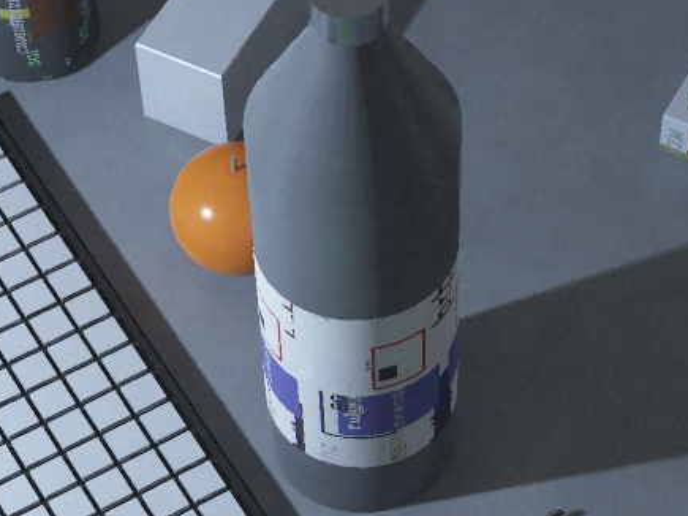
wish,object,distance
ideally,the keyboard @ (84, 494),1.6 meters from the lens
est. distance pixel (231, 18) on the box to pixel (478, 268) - 0.2 meters.
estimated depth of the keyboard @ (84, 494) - 1.2 meters.
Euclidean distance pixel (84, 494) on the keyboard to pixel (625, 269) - 0.3 meters.
